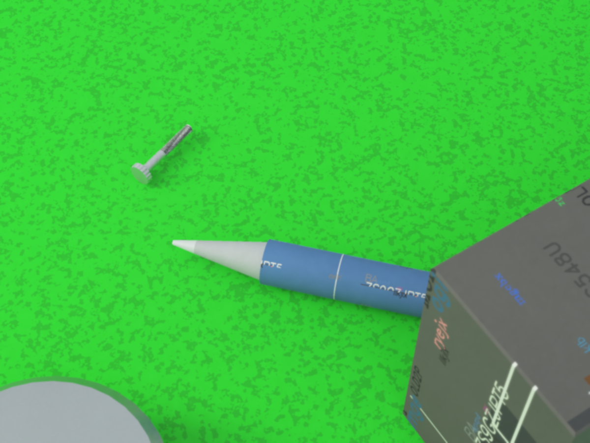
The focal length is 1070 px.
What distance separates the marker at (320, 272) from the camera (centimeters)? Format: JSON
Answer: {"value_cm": 40.3}
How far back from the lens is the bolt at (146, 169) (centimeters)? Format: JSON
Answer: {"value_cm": 44.1}
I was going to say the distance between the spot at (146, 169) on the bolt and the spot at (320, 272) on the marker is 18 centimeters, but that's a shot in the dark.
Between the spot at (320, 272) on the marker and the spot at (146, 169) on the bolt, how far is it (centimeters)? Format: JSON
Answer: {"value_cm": 9.1}
